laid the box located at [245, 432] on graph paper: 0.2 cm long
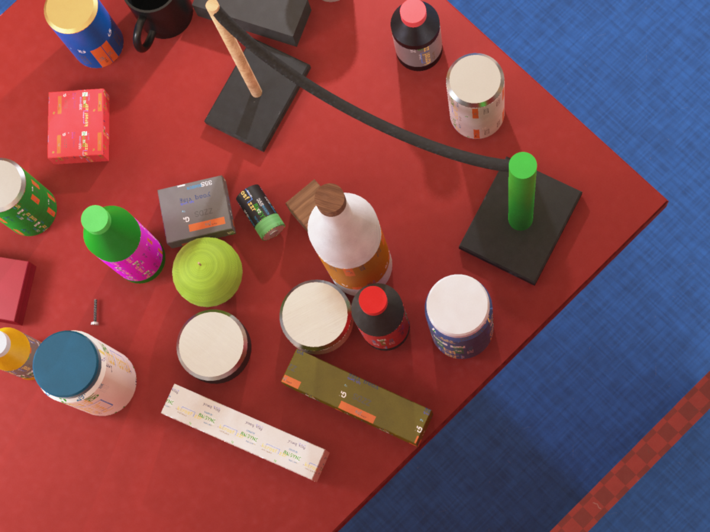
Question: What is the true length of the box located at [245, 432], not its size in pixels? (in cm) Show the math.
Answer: 0.2 cm can't be right, so I'll go by the picture.
Depth ~ 157.1 cm
Opposite edges: (168, 398), (323, 466)
Apparent span = sqrt((323 - 168)**2 + (466 - 398)**2) = 169 px
Focal length ~ 1370 px
True span = depth * apparent span / focal length = 157.1 * 169 / 1370 = 19.4 cm
